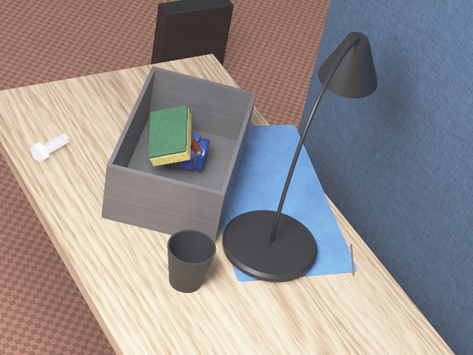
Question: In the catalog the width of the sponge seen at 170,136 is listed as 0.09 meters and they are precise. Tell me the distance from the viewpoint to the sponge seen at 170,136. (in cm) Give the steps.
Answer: Real span ≈ 9.0 cm (from the question)
Endpoints: (149, 135), (191, 135)
Apparent span = 191 − 149 = 42 px
Focal length ≈ 1070 px
Depth = focal length × real span / apparent span = 1070 × 9.0 / 42 = 229.3 cm
